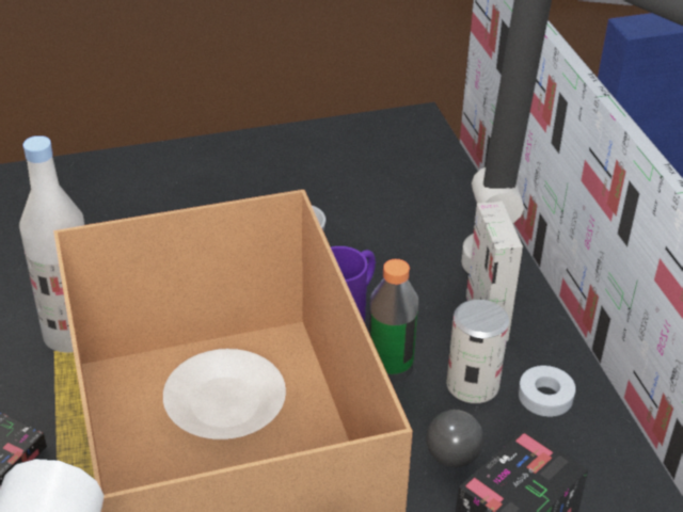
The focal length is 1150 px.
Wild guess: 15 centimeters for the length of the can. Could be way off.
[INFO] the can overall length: 13 centimeters.
